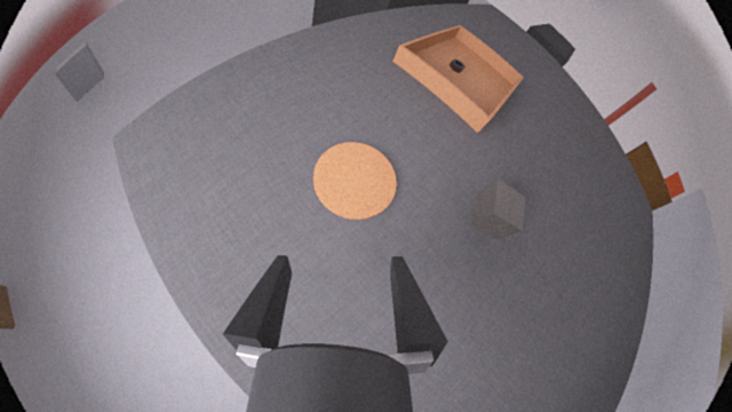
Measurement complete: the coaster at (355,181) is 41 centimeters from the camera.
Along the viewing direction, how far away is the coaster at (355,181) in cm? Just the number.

41

